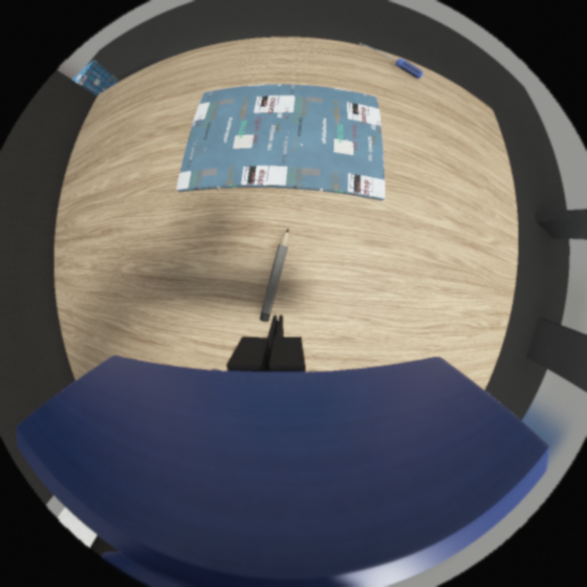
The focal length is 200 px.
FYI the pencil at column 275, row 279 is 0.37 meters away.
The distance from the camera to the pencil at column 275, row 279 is 0.37 meters.
